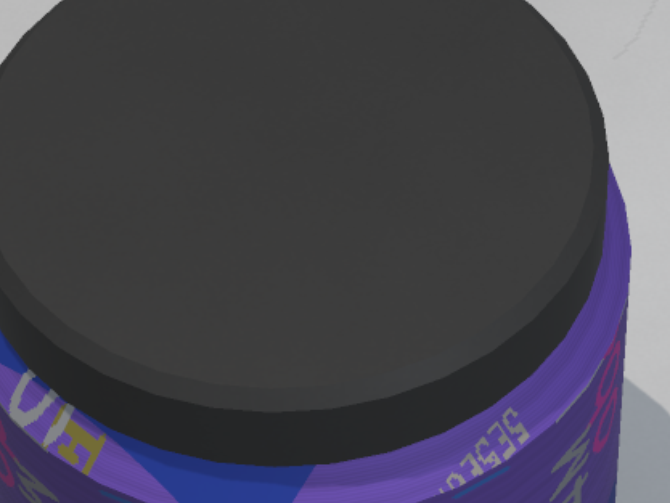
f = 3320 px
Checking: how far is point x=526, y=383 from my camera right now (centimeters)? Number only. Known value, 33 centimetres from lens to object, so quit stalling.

33

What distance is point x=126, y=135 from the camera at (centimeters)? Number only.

33.6

